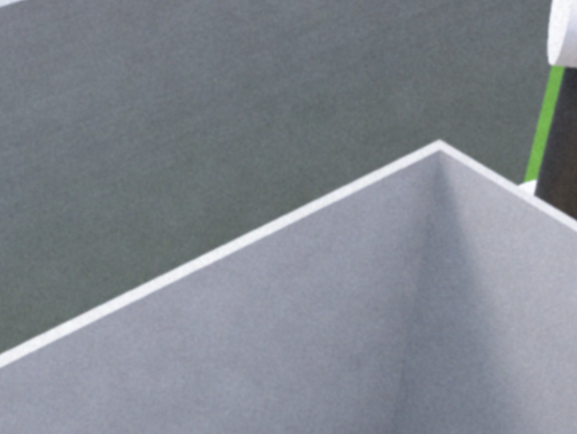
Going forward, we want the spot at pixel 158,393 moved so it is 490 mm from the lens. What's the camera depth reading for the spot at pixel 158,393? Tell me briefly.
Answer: 373 mm or so.
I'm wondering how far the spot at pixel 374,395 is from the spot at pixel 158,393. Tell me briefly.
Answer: Around 137 mm.
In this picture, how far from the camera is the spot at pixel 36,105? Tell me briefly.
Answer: Depth: 602 mm.
